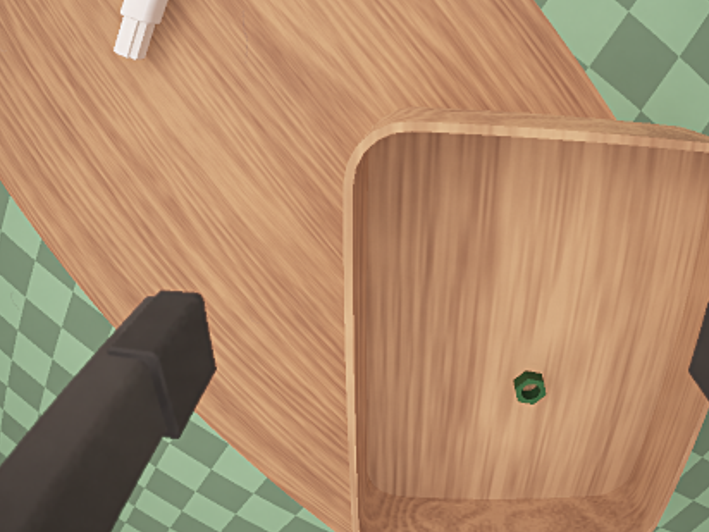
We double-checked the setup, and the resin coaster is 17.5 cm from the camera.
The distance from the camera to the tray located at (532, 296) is 20.3 cm.
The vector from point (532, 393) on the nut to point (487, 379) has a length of 2.1 cm.
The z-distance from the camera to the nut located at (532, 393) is 21.7 cm.
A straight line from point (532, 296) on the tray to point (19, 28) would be 25.7 cm long.
